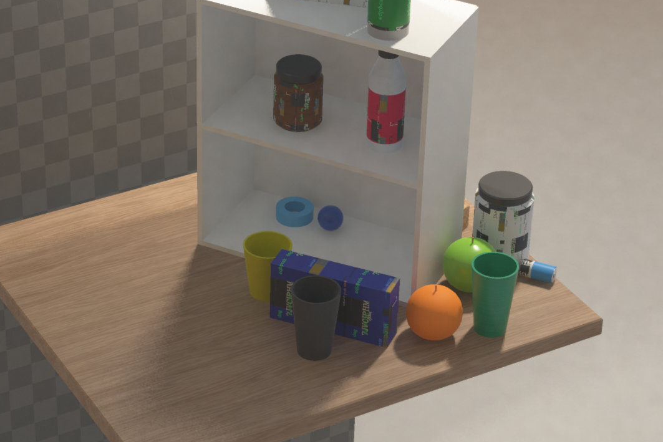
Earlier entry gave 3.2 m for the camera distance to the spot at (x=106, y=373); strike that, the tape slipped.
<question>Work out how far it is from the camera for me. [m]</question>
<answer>3.1 m</answer>
